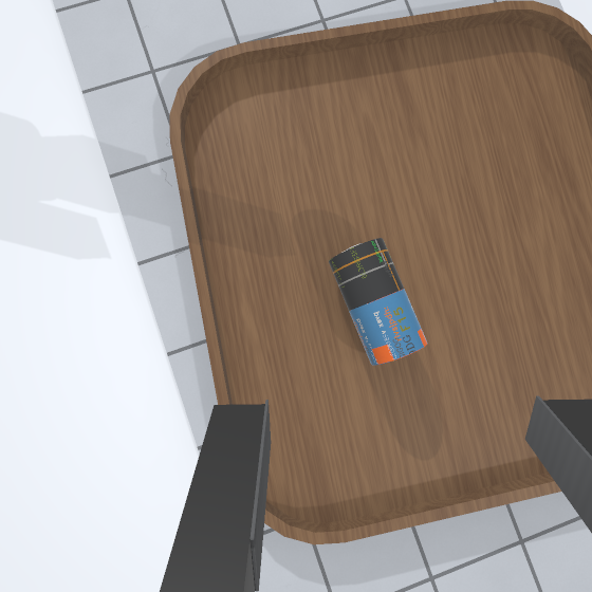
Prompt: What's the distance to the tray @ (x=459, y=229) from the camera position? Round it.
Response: 20 centimetres

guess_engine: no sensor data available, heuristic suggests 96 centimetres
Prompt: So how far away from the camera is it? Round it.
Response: 20 centimetres

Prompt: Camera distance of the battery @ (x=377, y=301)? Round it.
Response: 17 centimetres

